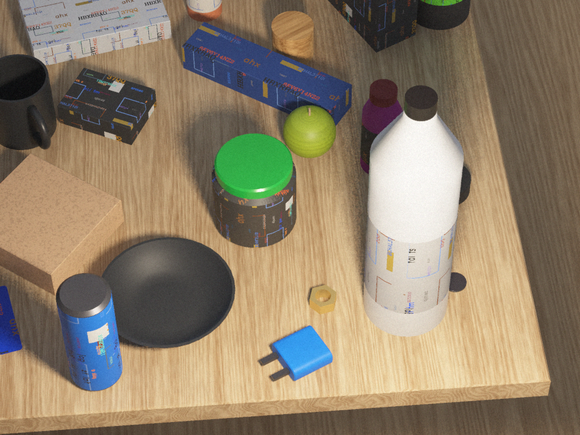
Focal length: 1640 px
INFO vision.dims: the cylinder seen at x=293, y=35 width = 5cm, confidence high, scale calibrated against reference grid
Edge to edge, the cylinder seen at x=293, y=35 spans 5cm.
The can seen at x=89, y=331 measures 5cm across.
